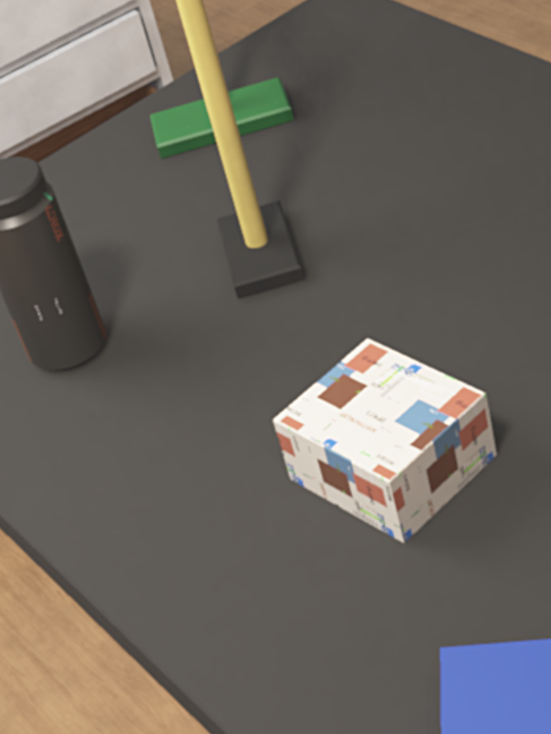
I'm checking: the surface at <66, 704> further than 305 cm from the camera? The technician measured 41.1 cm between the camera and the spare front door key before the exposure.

no

